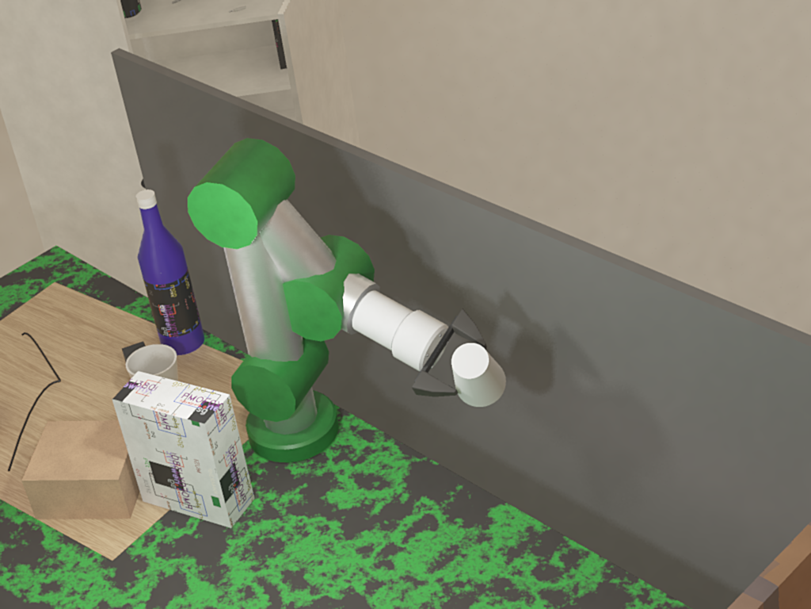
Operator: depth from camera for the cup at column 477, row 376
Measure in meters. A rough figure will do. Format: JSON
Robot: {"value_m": 2.1}
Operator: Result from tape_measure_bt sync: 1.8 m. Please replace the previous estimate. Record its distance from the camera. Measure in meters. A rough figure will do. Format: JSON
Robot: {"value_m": 1.8}
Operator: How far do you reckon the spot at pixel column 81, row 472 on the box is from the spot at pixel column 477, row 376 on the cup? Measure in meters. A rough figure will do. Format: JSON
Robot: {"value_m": 0.5}
